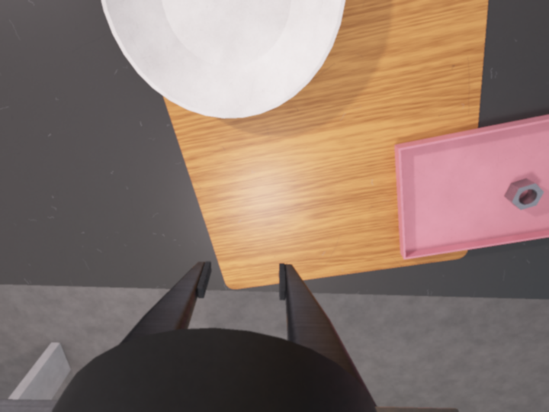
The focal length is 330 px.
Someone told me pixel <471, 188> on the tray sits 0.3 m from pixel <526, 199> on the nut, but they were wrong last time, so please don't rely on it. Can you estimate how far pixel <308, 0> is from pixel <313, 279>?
It's about 0.288 m.
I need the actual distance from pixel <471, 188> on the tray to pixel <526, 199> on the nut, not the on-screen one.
I'd say 0.055 m.
